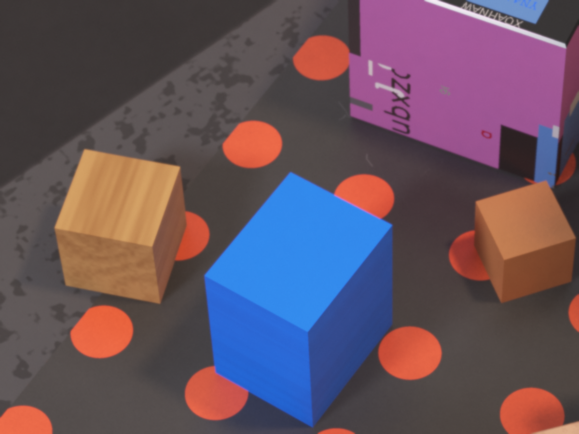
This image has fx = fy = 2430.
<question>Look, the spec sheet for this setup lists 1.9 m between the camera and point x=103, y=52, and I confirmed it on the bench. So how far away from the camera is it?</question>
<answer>1.9 m</answer>
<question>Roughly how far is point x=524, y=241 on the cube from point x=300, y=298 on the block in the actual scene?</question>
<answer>approximately 0.083 m</answer>
